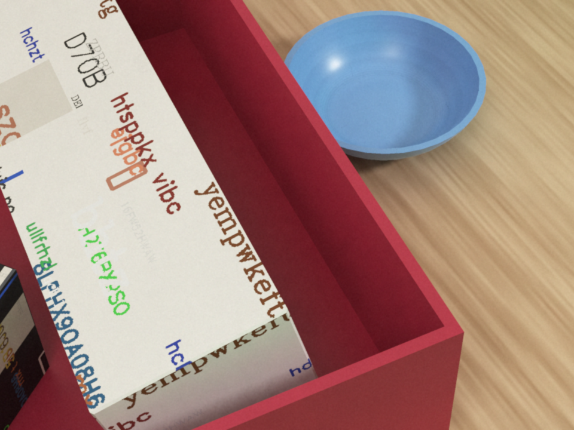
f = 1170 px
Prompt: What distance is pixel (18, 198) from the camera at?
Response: About 0.422m

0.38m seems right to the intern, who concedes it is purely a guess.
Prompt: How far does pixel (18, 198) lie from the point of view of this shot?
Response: About 0.422m

